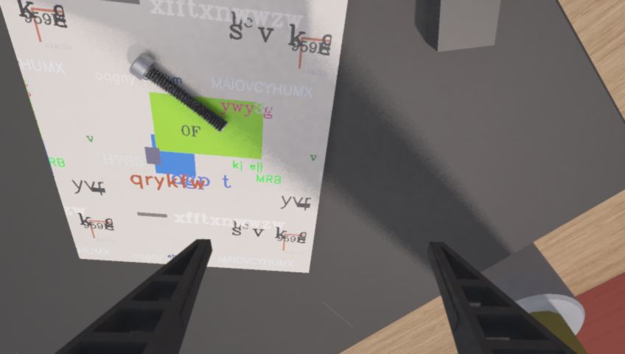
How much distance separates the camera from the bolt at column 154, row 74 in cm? 18.2 cm
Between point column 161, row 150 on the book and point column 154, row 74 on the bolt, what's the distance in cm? 4.9 cm
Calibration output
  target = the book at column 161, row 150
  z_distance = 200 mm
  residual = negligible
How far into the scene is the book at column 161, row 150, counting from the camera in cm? 20 cm
